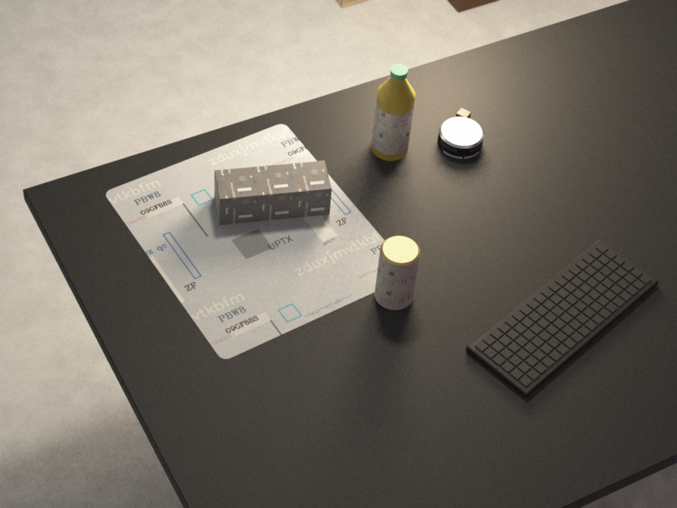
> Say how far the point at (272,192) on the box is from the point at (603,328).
They're about 0.61 metres apart.
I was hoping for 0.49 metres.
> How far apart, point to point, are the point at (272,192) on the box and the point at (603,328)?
About 0.61 metres apart.
